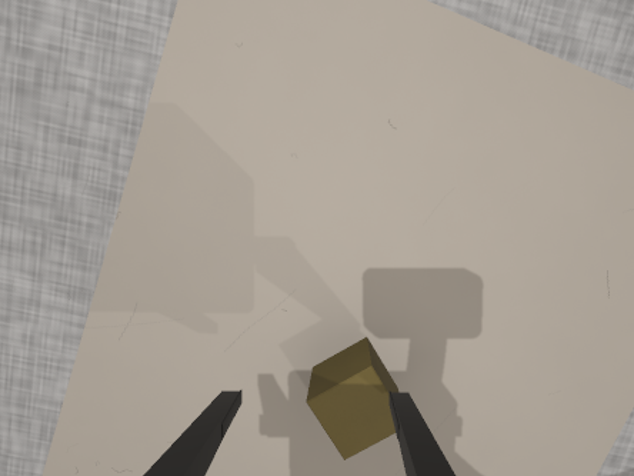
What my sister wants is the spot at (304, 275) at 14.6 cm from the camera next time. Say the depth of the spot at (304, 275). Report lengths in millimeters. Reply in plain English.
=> The distance from the camera to the spot at (304, 275) is 169 mm.
